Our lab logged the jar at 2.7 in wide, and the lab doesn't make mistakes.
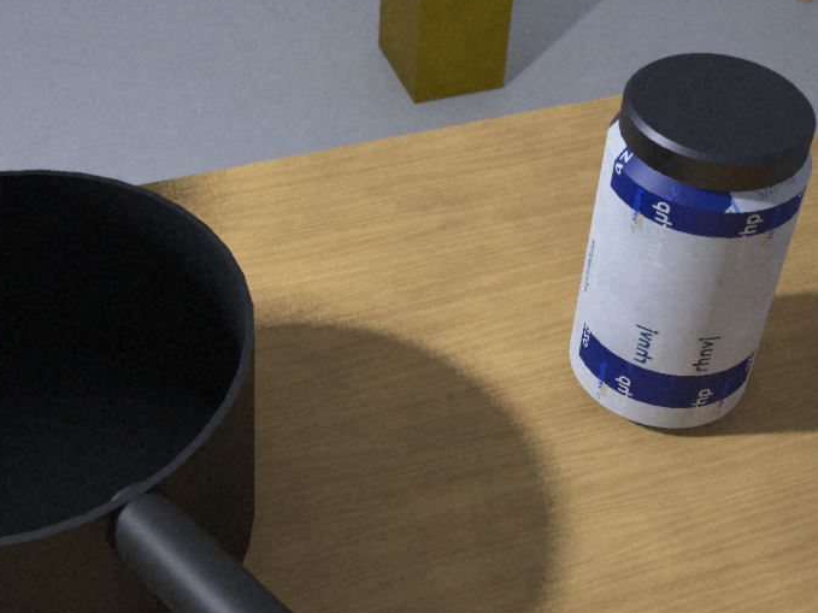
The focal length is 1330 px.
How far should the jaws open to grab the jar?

It's 2.7 in.

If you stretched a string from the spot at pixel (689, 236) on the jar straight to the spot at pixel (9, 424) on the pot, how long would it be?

I get 10.6 in.

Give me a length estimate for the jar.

5.7 in.

